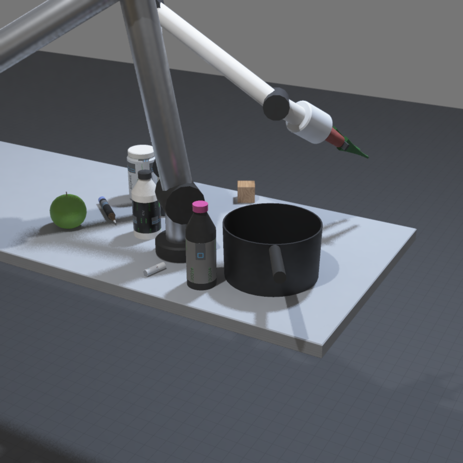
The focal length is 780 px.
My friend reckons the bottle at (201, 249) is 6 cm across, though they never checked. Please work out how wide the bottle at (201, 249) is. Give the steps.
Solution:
Distance from the camera ~ 151.4 cm
Opposite edges: (186, 245), (216, 245)
Span in pixels = 216 - 186 = 30 px
Actual span = distance from the camera * span in pixels / focal length = 151.4 * 30 / 780 = 5.8 cm
